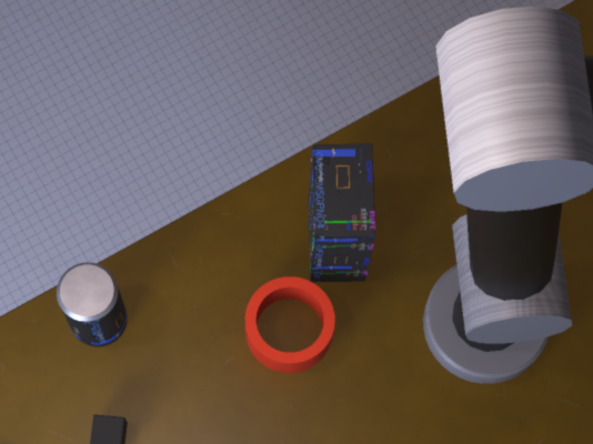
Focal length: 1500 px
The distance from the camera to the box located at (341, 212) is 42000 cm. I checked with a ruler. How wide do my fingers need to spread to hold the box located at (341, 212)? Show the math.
42000 cm can't be right, so I'll go by the picture.
Distance ≈ 157.4 cm
Opposite edges: (309, 212), (374, 212)
Apparent span = 374 - 309 = 65 px
Physical span = distance × apparent span / focal length = 157.4 × 65 / 1500 = 6.8 cm
